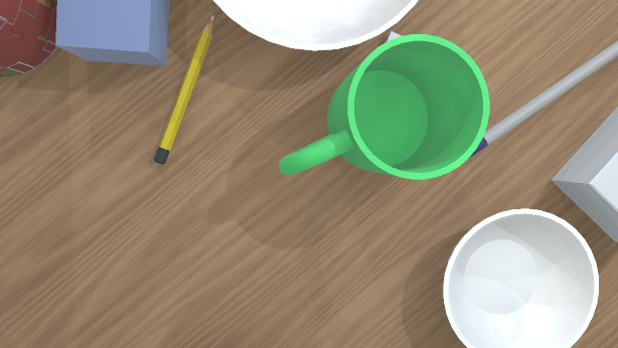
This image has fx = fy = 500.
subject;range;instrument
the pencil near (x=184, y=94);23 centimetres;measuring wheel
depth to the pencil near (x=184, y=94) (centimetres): 23
